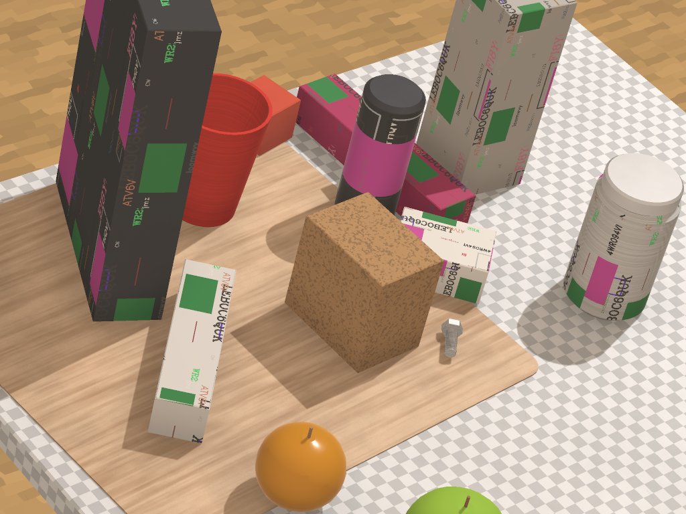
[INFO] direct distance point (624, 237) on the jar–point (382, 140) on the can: 0.2 metres
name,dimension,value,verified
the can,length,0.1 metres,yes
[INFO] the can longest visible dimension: 0.1 metres
